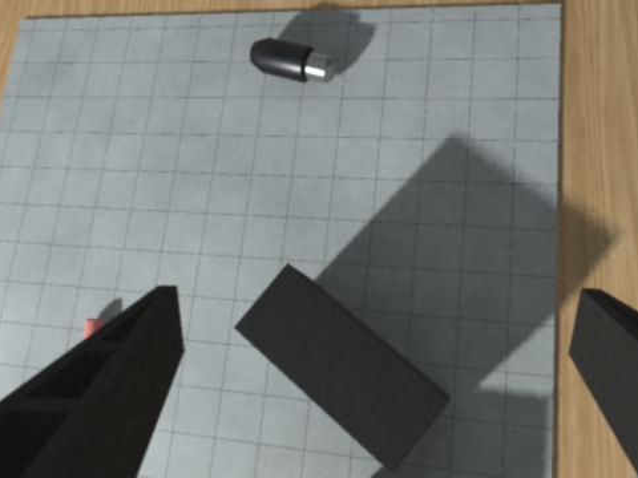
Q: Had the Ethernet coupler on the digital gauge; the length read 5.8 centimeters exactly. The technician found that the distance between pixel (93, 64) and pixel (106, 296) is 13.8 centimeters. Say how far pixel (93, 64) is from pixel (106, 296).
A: 13.8 centimeters.
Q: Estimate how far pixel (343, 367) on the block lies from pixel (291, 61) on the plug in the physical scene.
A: 15.6 centimeters.
